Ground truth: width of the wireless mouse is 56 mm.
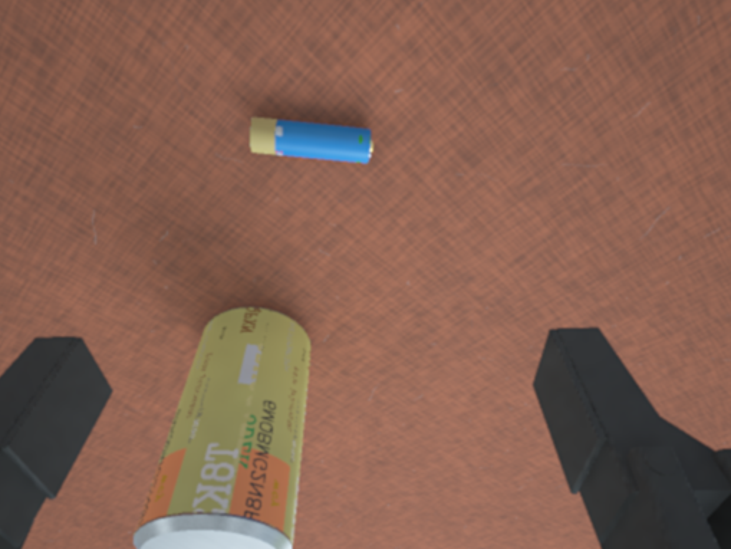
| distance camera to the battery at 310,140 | 187 mm. |
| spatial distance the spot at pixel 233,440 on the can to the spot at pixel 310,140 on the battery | 133 mm. |
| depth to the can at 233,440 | 197 mm. |
